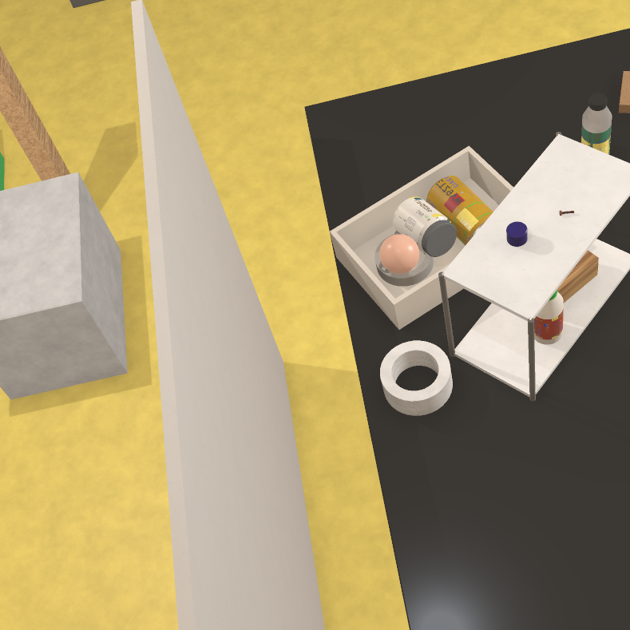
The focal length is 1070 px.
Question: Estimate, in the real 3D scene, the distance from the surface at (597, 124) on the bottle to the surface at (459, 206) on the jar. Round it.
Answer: 0.3m.

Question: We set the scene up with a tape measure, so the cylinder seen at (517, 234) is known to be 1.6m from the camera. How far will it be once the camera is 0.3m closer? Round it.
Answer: 1.3m.

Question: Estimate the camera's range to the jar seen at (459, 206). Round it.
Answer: 1.9m.

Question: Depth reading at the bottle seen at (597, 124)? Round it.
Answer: 1.9m.

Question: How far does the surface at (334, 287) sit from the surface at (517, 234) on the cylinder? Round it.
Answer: 1.5m.

